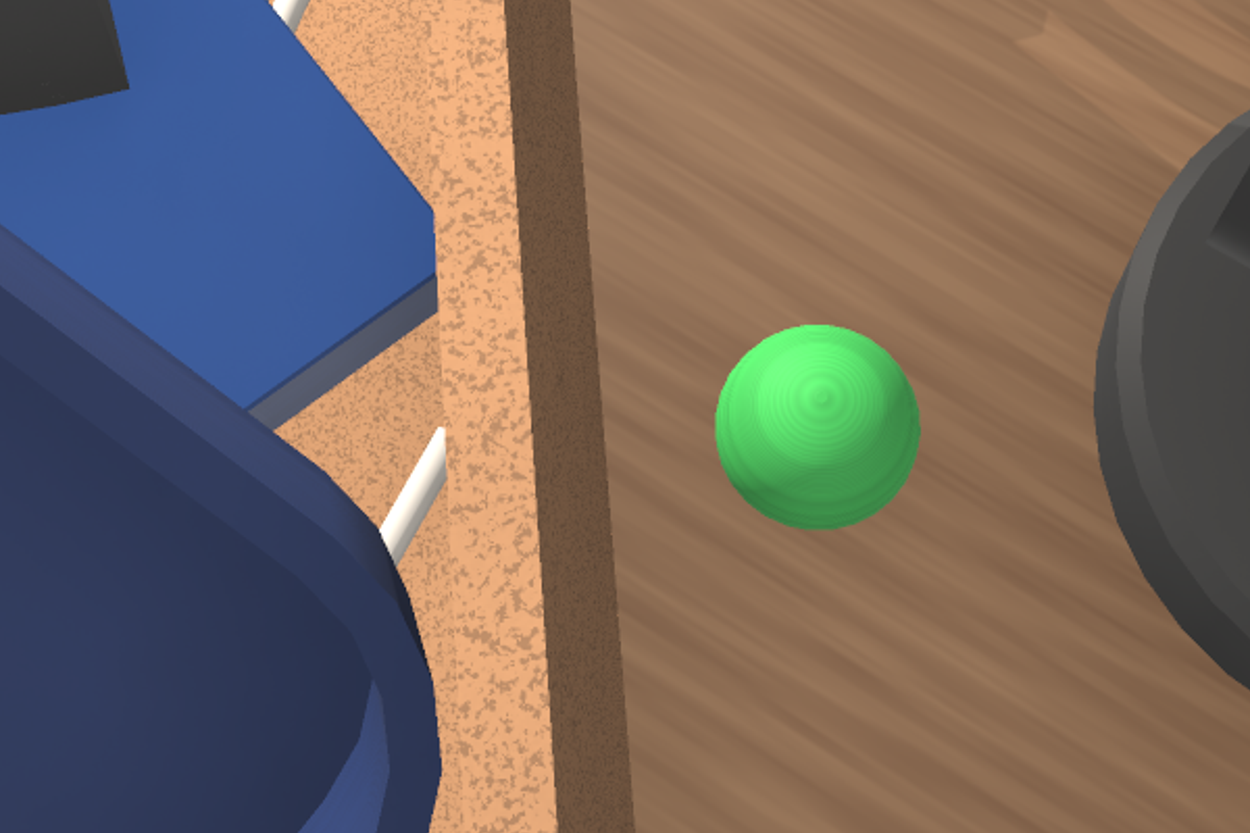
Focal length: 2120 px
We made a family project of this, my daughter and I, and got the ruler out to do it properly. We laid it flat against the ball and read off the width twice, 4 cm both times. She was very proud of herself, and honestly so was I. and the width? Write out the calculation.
Physical size = 4.0 cm (your figure)
No estimate is needed, so the answer is 4.0 cm.
